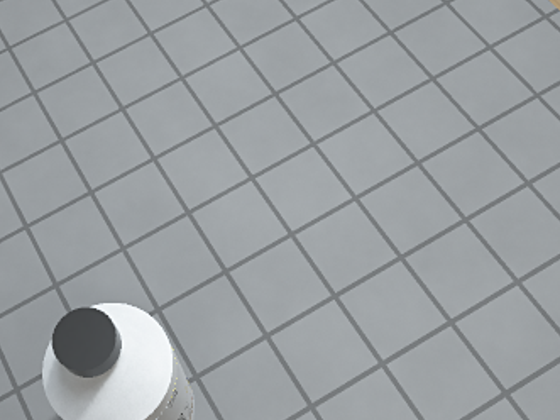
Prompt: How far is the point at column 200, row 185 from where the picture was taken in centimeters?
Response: Looks like 53.7 cm.

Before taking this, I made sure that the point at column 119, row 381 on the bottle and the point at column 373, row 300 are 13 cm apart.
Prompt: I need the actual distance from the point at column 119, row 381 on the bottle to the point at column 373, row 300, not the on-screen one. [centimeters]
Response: That's given as 13 cm.

